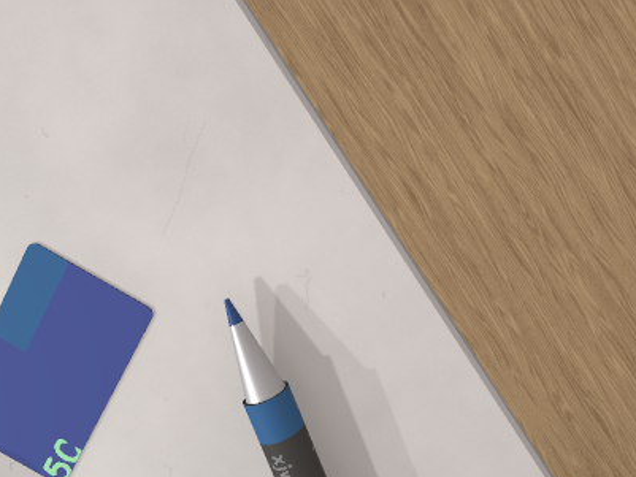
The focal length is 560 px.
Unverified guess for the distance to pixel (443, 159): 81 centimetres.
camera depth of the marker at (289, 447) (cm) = 19.8
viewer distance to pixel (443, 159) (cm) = 105.8
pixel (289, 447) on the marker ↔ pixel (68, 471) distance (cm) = 9.7
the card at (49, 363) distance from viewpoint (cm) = 22
